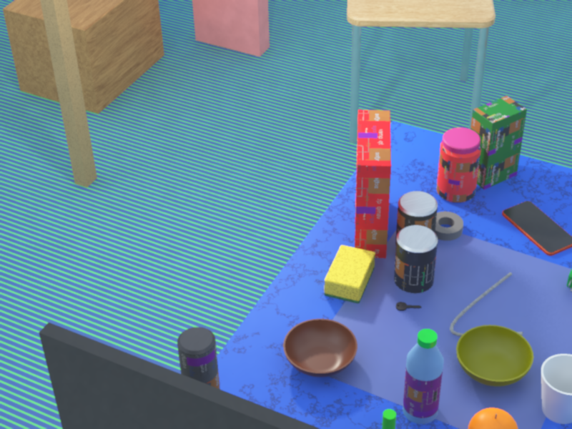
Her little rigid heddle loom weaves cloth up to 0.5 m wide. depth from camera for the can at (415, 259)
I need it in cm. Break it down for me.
Physical size: about 7.2 cm
Edge pixels: (395, 258), (435, 260)
Size in pixels = sqrt((435 - 395)^2 + (260 - 258)^2) = 40 px
Focal length: about 1050 px
Depth = focal length * physical size / size in pixels = 1050 * 7.2 / 40 = 189.0 cm
